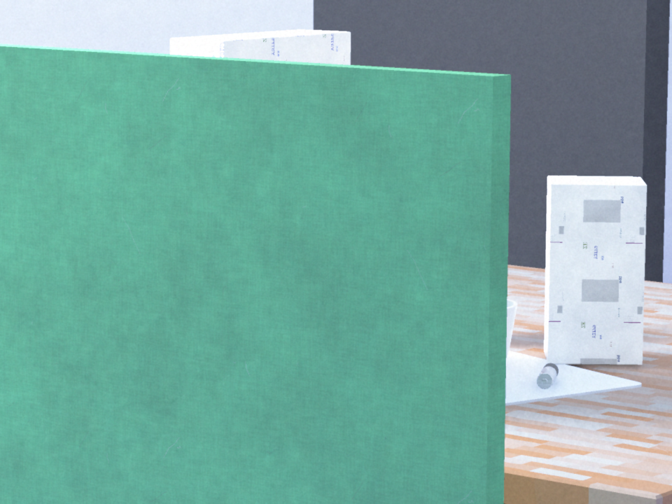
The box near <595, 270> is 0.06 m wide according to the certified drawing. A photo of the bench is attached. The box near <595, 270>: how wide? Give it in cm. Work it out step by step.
Physical size ≈ 6.0 cm (from the question)
There's nothing to calculate: the width is 6.0 cm.
